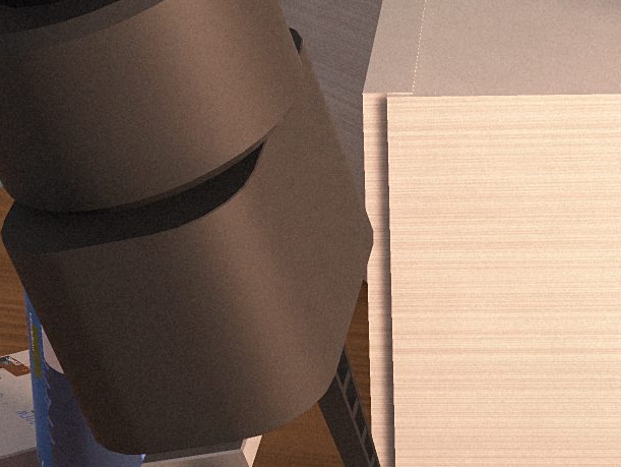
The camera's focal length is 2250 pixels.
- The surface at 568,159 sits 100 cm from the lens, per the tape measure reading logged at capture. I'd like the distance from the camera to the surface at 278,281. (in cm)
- The range from the camera to the surface at 278,281 is 62 cm.
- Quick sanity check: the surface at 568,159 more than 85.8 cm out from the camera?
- Yes
